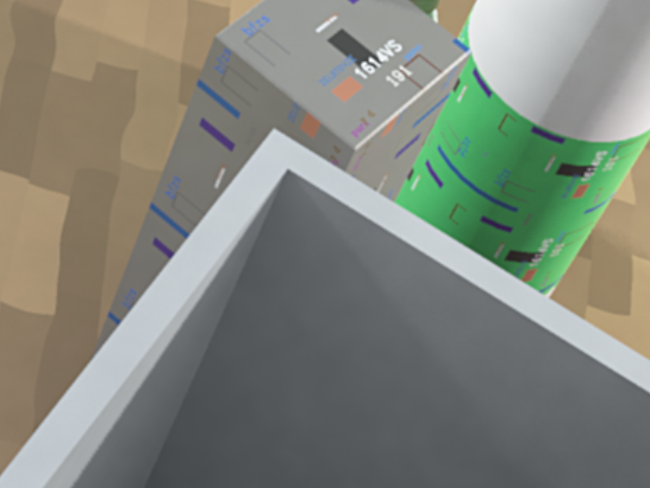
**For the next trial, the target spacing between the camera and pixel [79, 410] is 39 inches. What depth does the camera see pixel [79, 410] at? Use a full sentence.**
The range from the camera to pixel [79, 410] is 28.4 inches.

